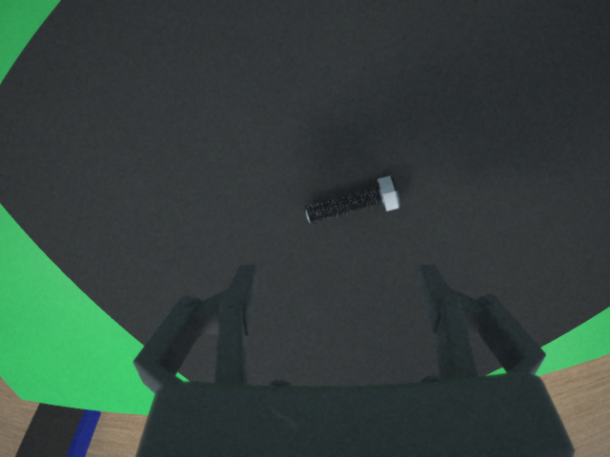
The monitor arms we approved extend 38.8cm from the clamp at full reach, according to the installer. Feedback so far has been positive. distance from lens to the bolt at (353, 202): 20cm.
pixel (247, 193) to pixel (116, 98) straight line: 9.3cm
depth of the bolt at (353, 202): 20cm
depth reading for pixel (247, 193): 21.1cm
